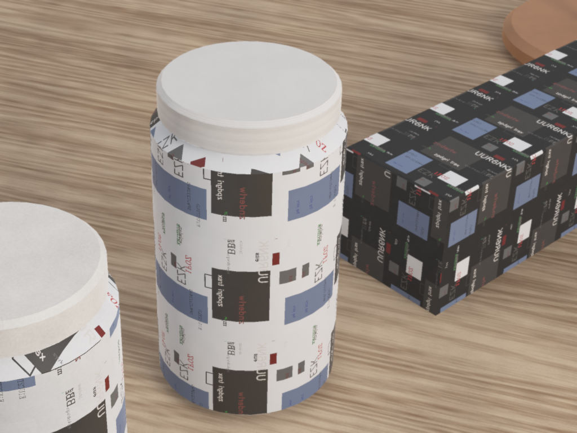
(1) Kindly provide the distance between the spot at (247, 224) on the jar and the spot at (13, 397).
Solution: 0.124m
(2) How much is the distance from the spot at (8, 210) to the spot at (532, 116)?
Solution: 0.309m
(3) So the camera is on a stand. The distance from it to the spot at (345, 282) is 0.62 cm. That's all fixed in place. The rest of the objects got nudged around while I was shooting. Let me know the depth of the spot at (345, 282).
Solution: It looks closer to 0.616m, so I'd double-check that 0.62 cm.
